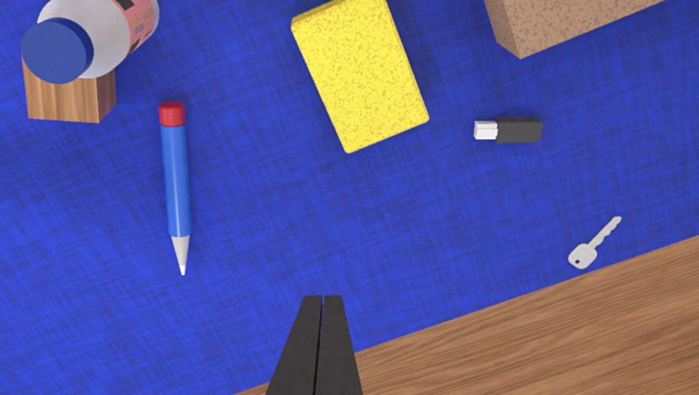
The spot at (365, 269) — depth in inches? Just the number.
20.9

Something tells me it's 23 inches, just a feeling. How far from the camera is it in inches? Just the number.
20.9

